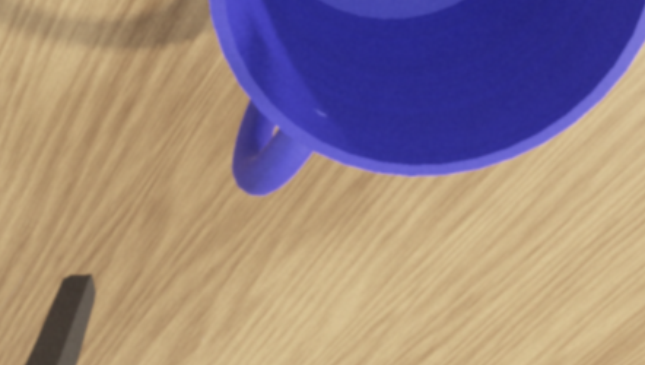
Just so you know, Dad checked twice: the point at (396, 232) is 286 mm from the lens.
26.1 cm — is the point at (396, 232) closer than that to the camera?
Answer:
Nope.
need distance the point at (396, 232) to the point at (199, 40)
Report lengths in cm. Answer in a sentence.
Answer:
I get 10.5 cm.
